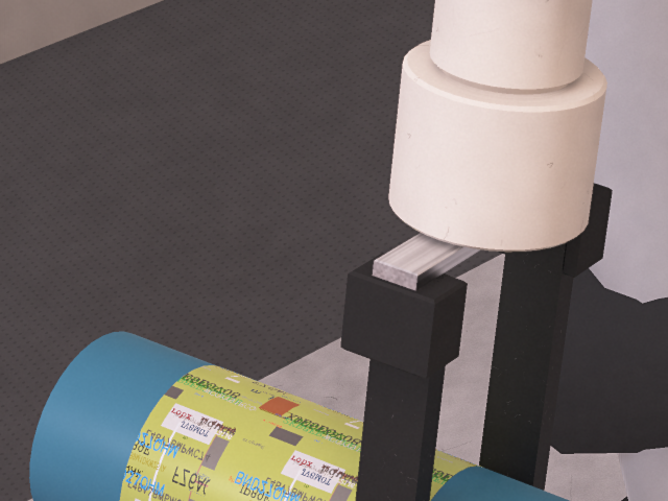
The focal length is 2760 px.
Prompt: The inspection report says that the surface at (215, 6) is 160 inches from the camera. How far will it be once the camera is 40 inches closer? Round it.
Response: 120 inches

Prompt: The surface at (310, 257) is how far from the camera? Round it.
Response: approx. 135 inches

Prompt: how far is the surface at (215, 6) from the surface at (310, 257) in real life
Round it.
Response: approx. 30 inches

